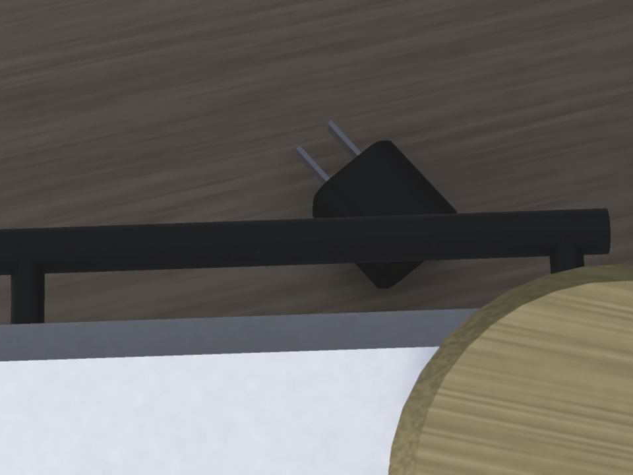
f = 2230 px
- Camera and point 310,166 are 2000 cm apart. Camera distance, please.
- About 68 cm, going by the photo. Is 2000 cm a typo?
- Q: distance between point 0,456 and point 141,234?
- approximately 8.4 cm
